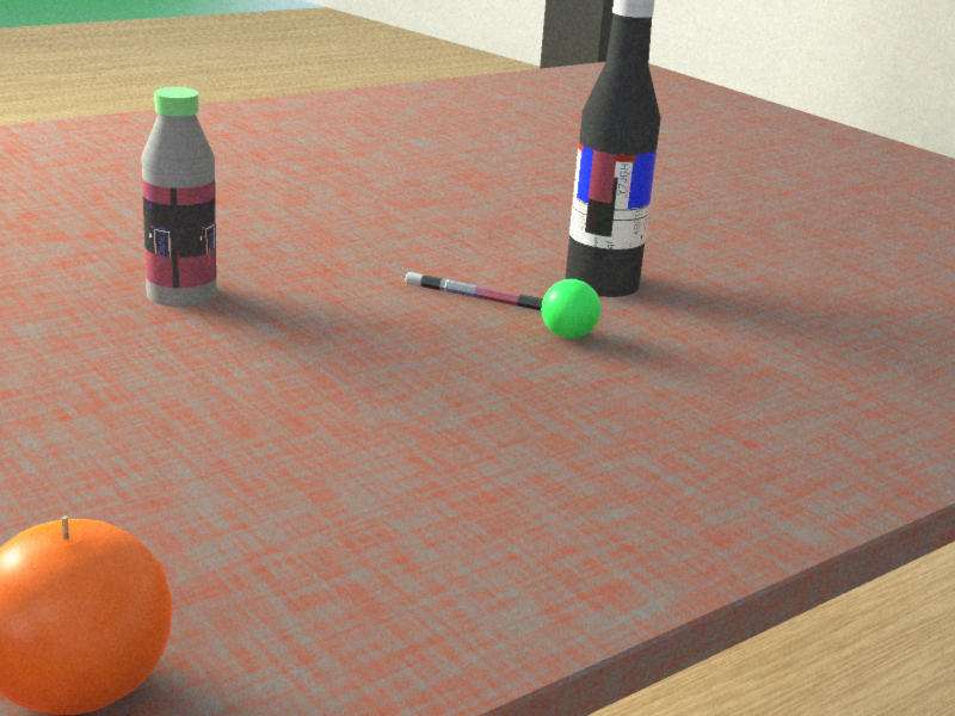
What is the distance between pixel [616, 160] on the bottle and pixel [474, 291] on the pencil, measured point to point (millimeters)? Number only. 146
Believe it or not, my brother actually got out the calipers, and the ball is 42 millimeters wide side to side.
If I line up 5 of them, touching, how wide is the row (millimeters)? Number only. 210
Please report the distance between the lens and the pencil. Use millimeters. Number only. 1041
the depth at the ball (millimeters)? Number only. 959
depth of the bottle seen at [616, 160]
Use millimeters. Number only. 1019
